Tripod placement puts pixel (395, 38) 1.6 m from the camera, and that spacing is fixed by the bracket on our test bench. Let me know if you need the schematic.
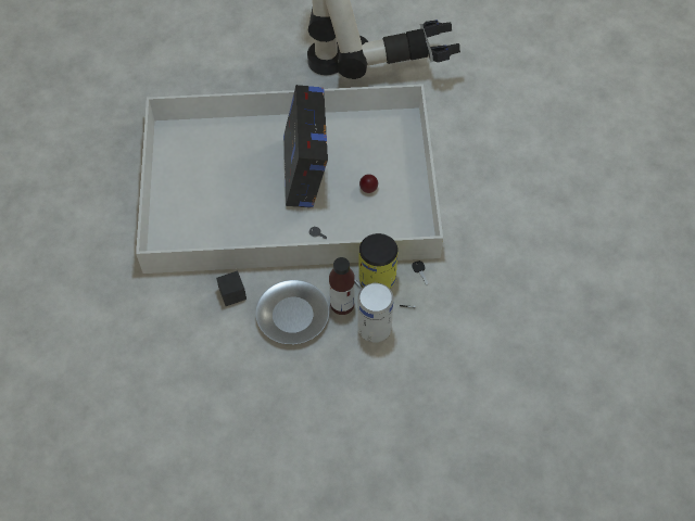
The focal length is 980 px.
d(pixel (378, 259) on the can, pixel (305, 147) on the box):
0.2 m
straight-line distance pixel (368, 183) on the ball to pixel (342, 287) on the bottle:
0.2 m
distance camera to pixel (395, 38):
1.6 m
